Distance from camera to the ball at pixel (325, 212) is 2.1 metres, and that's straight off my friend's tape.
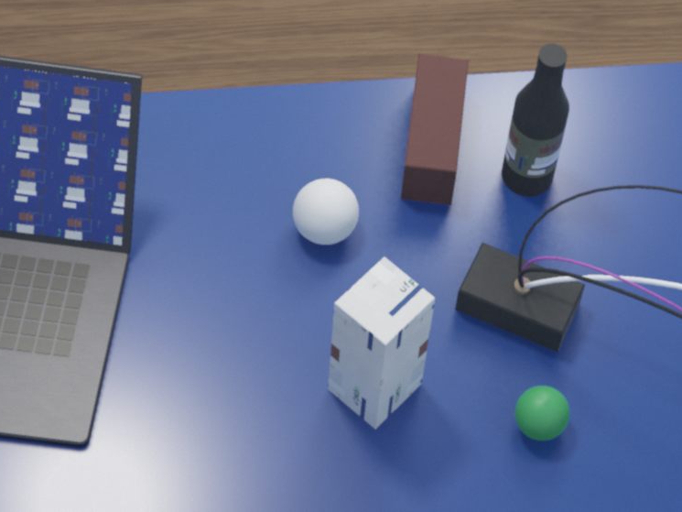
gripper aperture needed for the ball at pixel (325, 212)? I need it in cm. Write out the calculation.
Distance = 210.0 cm (from the question)
Edge pixels: (293, 211), (358, 211)
Span in pixels = 358 - 293 = 65 px
Focal length ≈ 2040 px
Physical span = distance × span in pixels / focal length = 210.0 × 65 / 2040 = 6.7 cm
